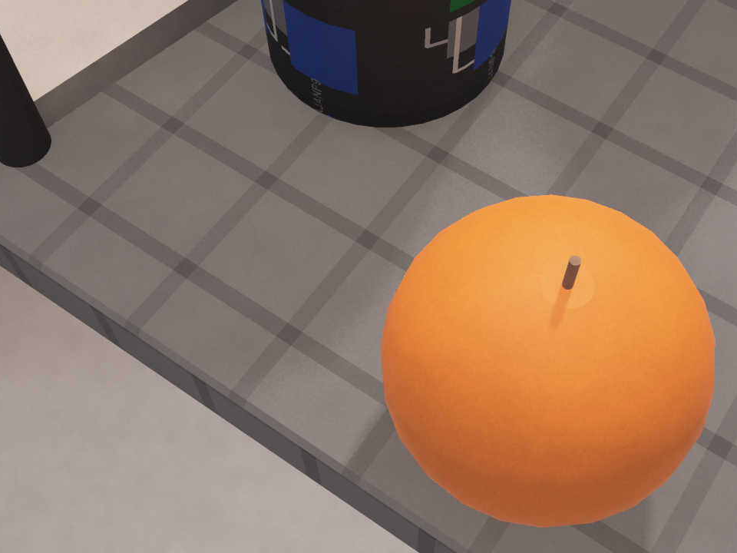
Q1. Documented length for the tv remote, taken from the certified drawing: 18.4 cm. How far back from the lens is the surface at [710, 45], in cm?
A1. 34

